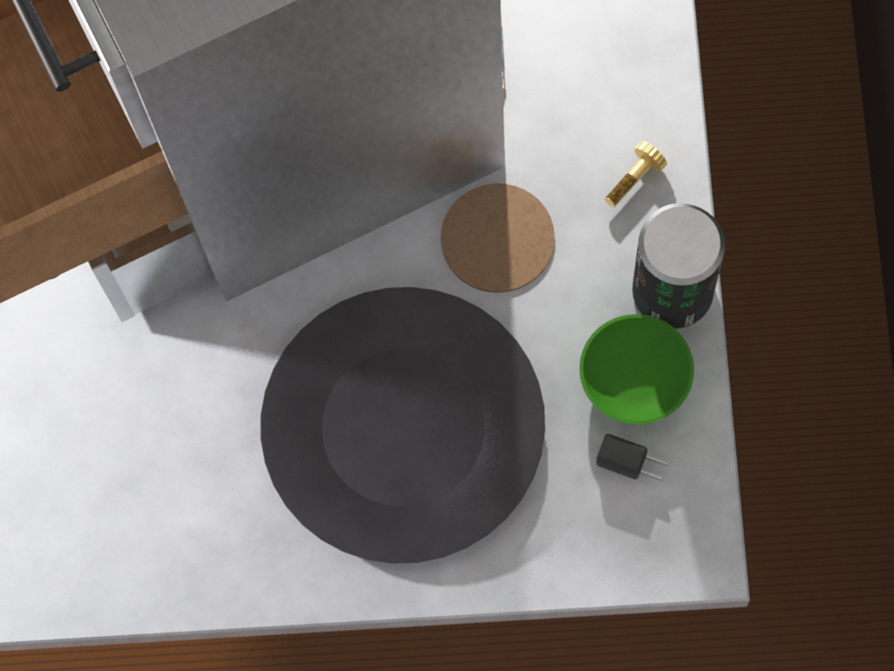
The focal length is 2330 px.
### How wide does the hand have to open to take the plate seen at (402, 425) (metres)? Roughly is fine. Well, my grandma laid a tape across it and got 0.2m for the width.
0.2m.

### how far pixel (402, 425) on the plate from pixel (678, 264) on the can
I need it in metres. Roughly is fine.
0.2m.

